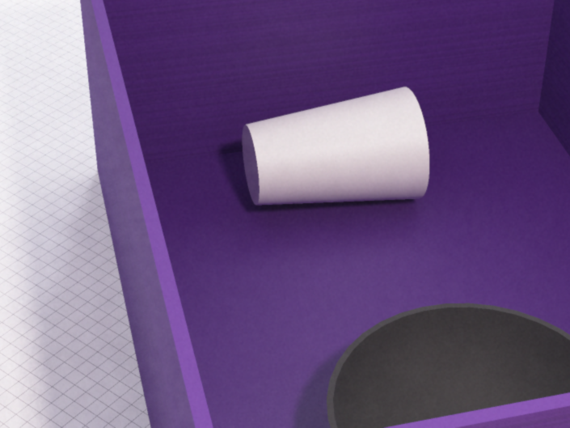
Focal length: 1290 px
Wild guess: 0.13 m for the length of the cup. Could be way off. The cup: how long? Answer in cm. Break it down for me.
Depth ≈ 74.9 cm
Endpoints: (242, 150), (426, 142)
Apparent size = √((426 - 242)² + (150 - 142)²) = 184 px
Physical size = depth · apparent size / focal length = 74.9 · 184 / 1290 = 10.7 cm
